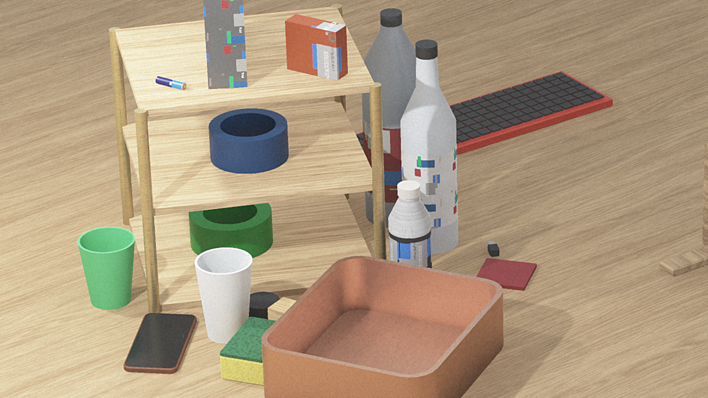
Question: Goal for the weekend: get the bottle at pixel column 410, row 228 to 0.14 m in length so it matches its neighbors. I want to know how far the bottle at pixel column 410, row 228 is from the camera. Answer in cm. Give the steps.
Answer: Real size ≈ 11.3 cm
Endpoints: (408, 180), (410, 263)
Apparent size = √((410 - 408)² + (263 - 180)²) = 83 px
Focal length ≈ 3070 px
Depth = focal length · real size / apparent size = 3070 · 11.3 / 83 = 418.0 cm
